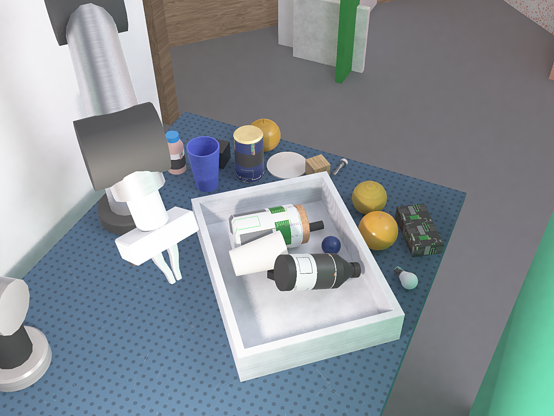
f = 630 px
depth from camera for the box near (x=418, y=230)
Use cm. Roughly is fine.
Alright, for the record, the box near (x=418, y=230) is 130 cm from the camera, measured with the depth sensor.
The stated value is 130 cm.
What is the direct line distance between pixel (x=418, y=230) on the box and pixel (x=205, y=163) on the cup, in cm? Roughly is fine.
It comes to 47 cm.
